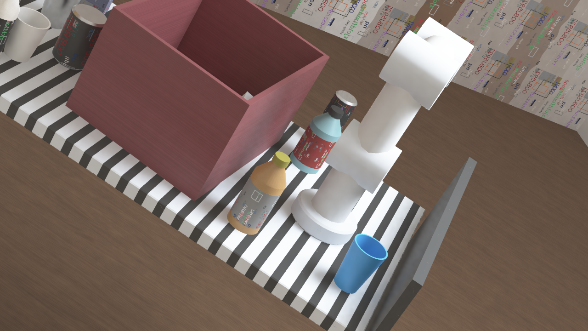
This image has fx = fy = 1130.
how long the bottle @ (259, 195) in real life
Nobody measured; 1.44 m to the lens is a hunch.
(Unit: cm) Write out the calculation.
Depth ≈ 200.3 cm
Opposite edges: (238, 230), (285, 153)
Size in the image = √((285 − 238)² + (230 − 153)²) = 90 px
Real size = depth × size in the image ÷ focal length = 200.3 × 90 ÷ 1130 = 16.0 cm
